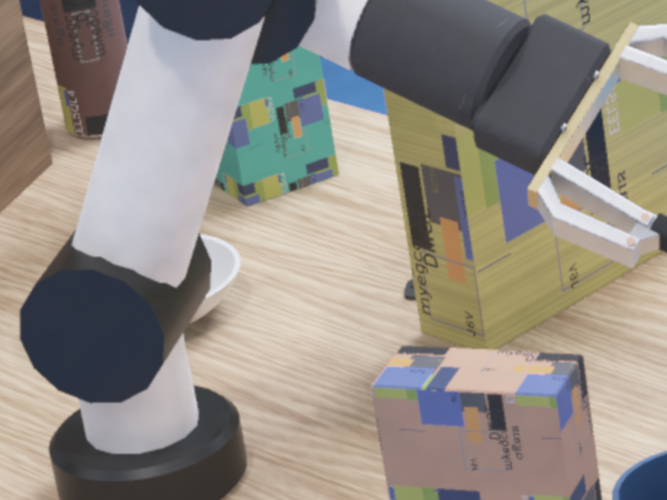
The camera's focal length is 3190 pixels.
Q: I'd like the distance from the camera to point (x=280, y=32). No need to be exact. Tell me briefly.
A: Point (x=280, y=32) has a depth from the camera of 1.6 metres.
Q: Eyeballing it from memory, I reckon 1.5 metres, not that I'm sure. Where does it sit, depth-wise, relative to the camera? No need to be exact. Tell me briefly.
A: Measured from the camera, point (x=280, y=32) is 1.6 metres away.
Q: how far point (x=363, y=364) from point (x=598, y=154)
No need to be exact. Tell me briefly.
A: The vector from point (x=363, y=364) to point (x=598, y=154) has a length of 0.2 metres.
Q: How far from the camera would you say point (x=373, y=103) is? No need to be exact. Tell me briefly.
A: Point (x=373, y=103) has a depth from the camera of 4.2 metres.
